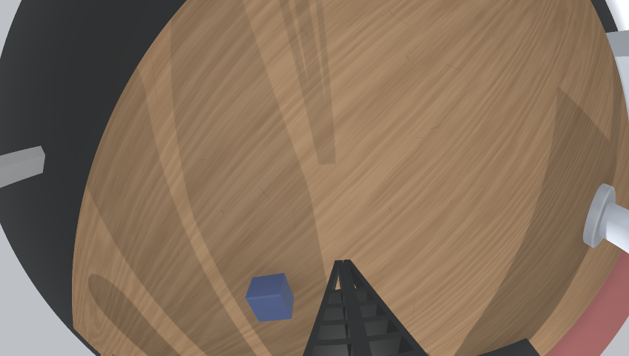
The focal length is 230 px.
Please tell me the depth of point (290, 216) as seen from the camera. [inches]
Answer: 5.3
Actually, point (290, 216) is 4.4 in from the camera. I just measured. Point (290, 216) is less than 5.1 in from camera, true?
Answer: Yes
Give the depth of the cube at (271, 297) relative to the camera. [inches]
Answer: 4
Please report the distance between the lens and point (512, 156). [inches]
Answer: 4.1
